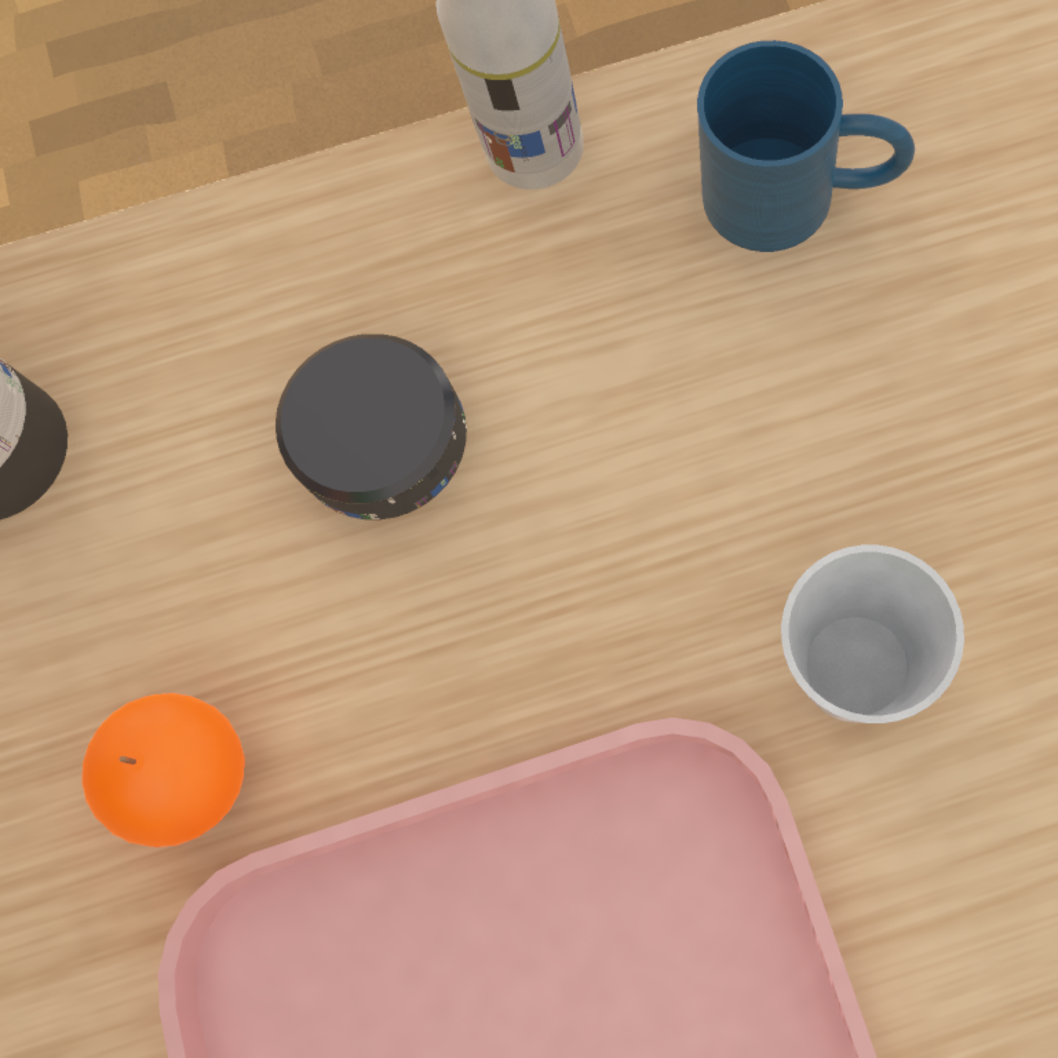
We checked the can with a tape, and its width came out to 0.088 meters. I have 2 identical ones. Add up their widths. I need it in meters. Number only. 0.176
